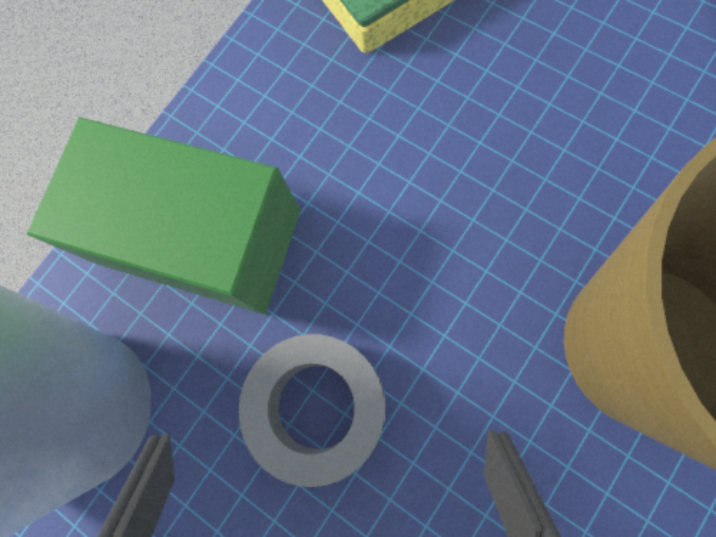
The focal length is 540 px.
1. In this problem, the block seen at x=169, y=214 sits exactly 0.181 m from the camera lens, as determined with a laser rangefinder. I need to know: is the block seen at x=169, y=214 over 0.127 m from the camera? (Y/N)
Y
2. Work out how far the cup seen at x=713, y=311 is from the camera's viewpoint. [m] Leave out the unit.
0.202
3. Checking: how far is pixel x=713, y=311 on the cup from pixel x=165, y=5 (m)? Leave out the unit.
1.213
